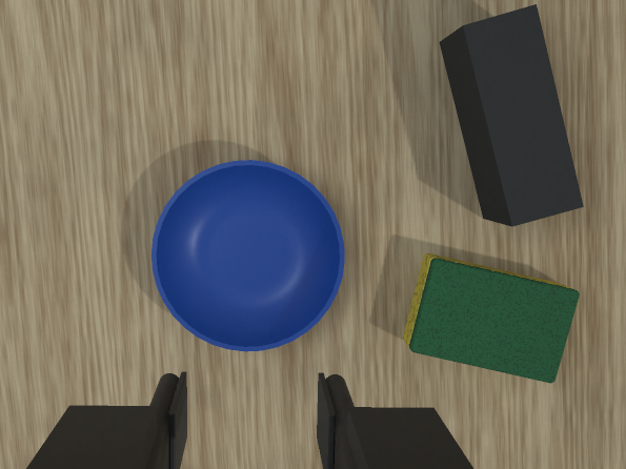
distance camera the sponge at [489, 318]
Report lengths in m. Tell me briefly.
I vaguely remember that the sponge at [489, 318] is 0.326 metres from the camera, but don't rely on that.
Around 0.424 metres.
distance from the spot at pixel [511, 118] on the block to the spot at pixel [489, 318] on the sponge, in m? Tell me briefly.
About 0.12 metres apart.
